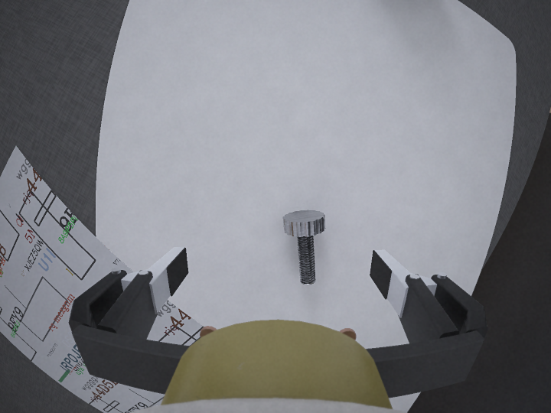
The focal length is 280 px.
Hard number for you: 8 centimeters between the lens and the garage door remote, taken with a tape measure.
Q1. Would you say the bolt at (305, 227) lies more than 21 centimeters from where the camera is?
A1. No

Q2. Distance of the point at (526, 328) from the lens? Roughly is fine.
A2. Approximately 33 centimeters

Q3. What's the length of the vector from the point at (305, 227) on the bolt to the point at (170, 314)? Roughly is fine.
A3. Approximately 13 centimeters

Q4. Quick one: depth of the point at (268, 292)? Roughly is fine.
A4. Approximately 21 centimeters

